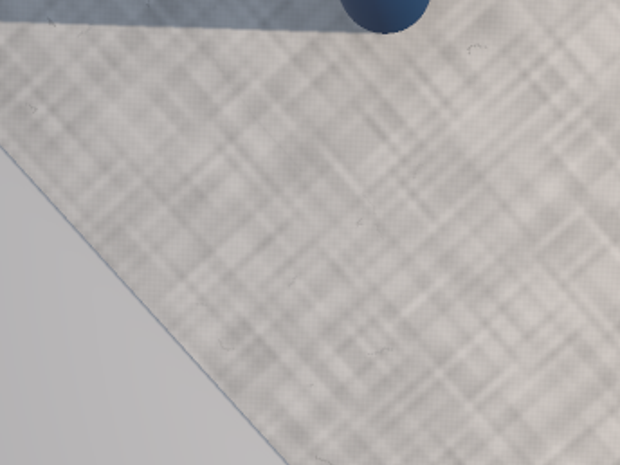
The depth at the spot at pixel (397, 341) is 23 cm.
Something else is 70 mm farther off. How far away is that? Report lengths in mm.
300 mm
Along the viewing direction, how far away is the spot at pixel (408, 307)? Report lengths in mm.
230 mm
